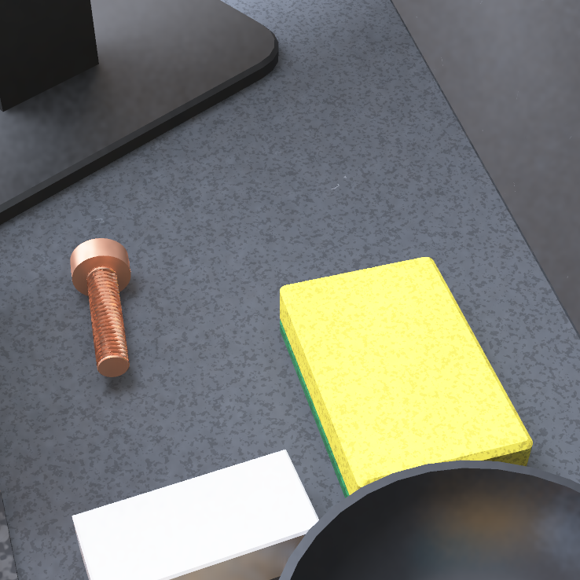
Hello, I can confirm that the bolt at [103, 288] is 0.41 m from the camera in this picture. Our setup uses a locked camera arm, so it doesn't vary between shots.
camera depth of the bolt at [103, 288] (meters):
0.41
